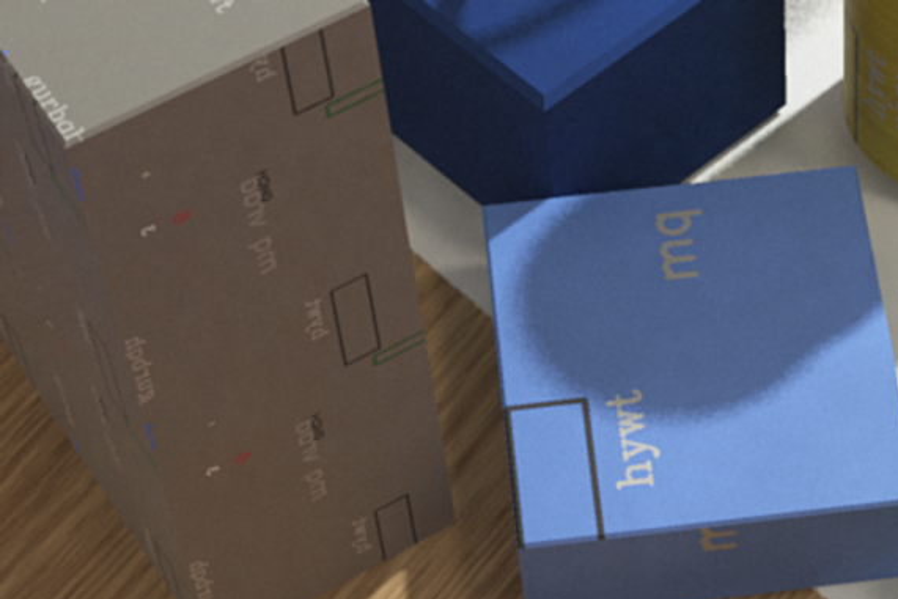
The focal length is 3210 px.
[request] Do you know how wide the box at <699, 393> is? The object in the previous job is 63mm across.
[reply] approx. 80mm
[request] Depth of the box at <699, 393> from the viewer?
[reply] approx. 650mm
